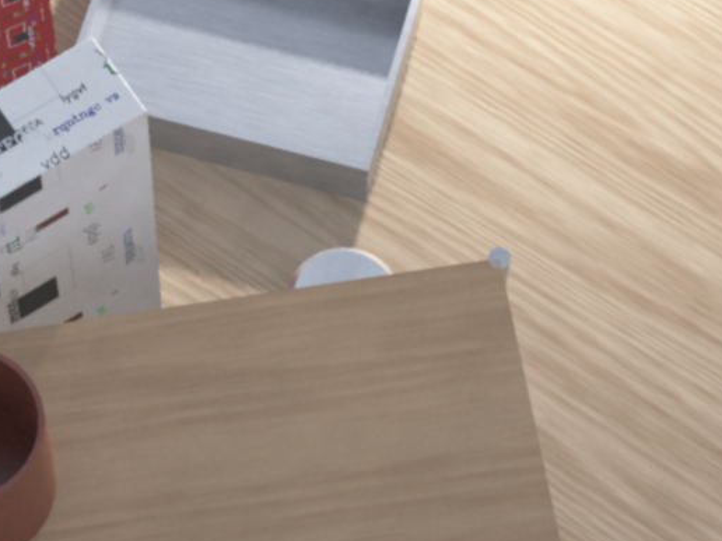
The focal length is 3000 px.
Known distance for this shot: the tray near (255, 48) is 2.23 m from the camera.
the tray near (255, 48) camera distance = 2.23 m.
